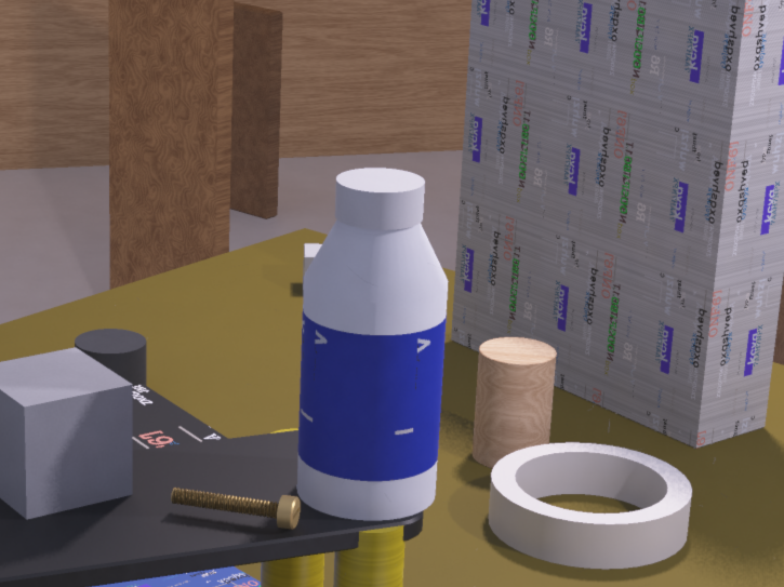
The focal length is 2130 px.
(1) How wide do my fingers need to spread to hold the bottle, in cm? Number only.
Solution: 5
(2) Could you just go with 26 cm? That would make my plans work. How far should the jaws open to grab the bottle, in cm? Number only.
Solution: 5
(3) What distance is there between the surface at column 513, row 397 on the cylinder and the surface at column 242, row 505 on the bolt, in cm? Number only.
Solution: 41
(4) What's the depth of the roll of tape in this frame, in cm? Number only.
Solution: 102
